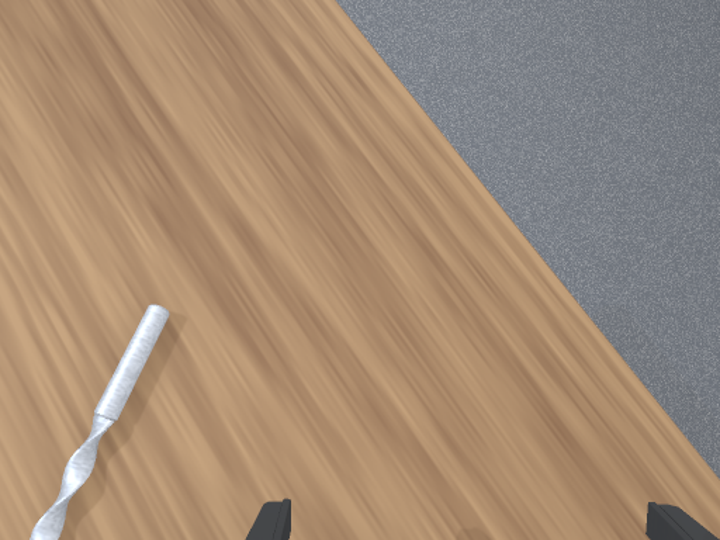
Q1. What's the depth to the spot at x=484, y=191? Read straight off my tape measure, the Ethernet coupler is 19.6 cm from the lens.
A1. Approximately 18.6 cm

